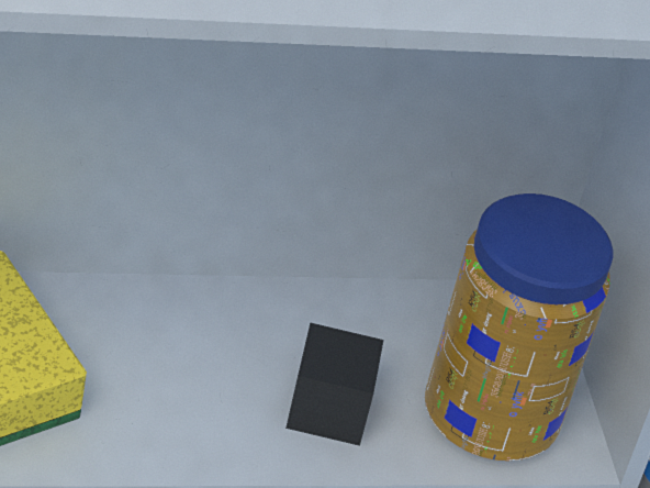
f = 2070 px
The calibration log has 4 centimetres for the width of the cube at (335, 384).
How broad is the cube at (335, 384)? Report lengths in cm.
4
